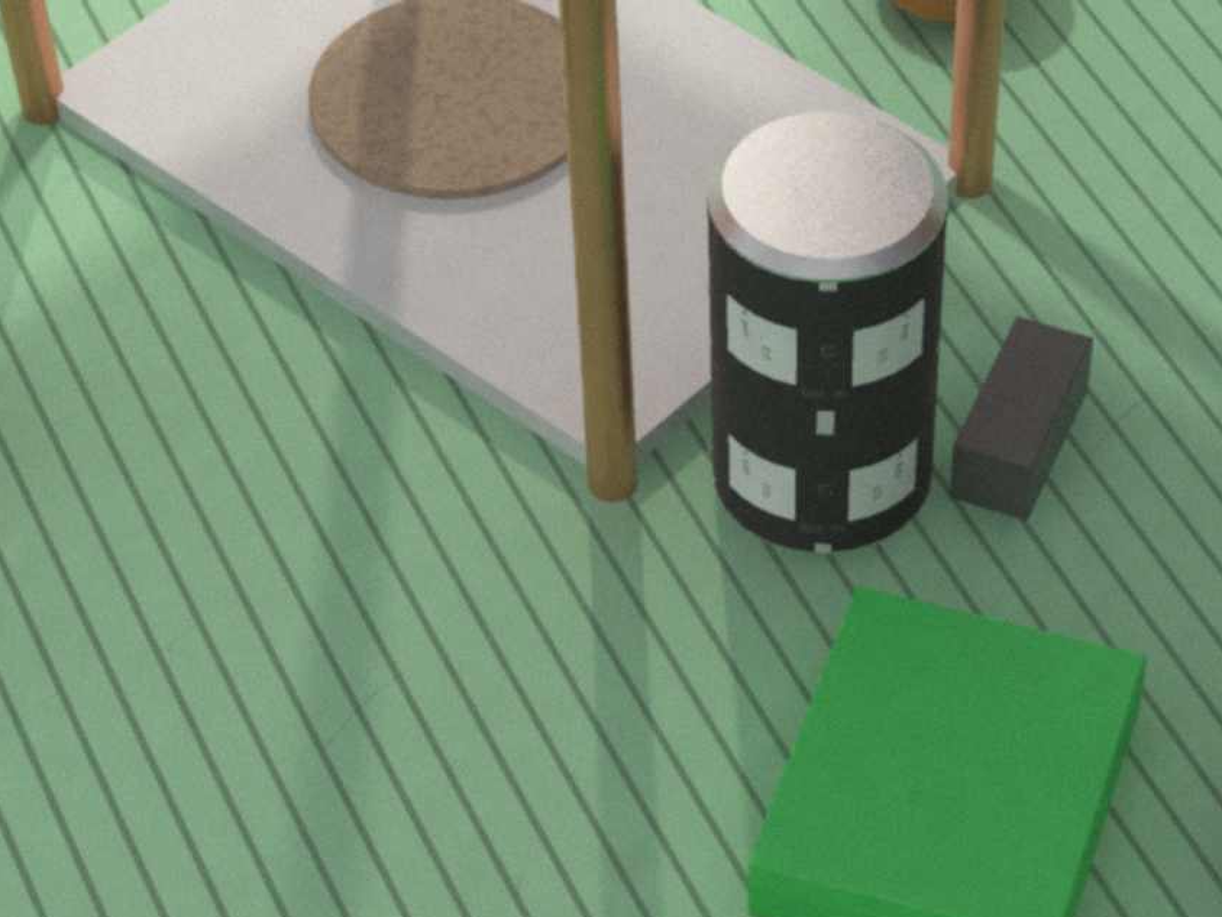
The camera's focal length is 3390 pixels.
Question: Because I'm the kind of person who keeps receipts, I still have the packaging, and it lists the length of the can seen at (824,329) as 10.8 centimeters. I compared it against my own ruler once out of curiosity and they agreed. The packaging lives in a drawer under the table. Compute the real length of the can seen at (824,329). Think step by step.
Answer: True size = 10.8 cm, as given
So the length is 10.8 cm.
